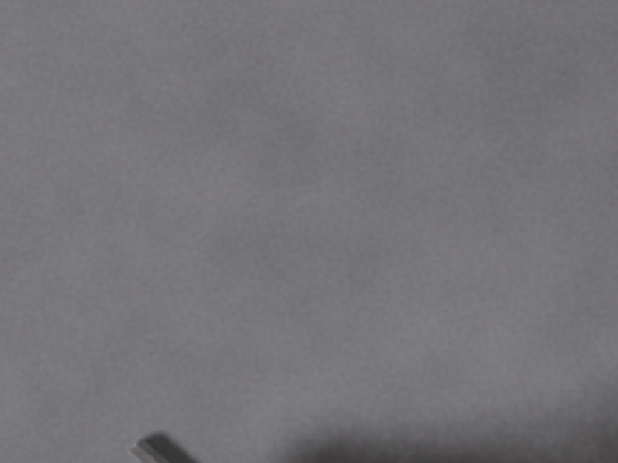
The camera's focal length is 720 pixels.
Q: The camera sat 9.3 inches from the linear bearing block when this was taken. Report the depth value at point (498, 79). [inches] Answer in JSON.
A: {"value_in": 6.2}
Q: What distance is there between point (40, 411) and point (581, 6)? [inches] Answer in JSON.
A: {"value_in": 5.4}
